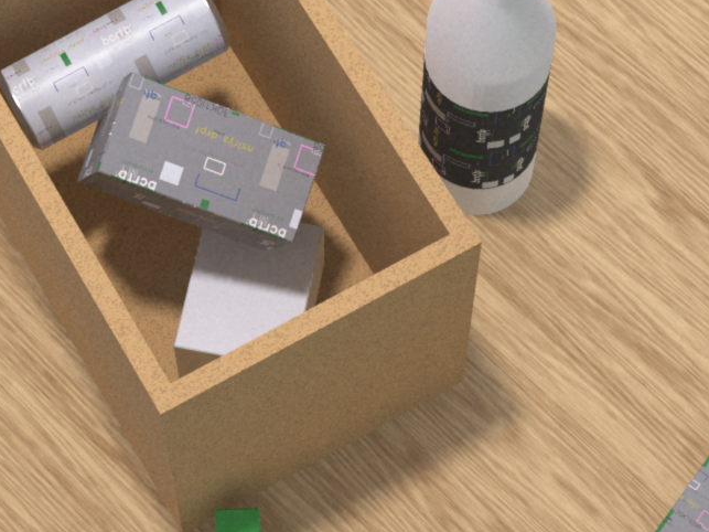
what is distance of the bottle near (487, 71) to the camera 1.47 meters
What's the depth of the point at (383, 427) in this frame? 1.59 meters
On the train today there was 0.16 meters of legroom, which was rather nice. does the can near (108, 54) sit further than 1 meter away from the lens yep
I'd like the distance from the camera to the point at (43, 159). 1.66 meters
